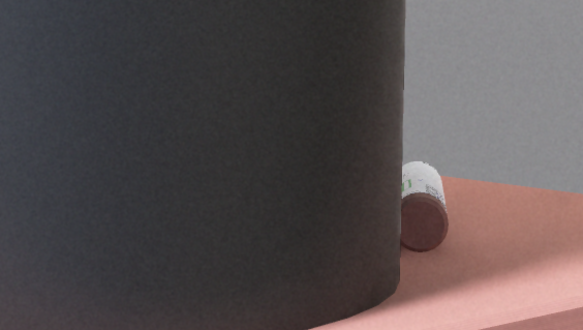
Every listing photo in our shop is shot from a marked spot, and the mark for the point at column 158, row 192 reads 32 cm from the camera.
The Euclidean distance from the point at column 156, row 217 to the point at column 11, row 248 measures 2.2 cm.
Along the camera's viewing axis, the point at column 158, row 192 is 32 cm out.
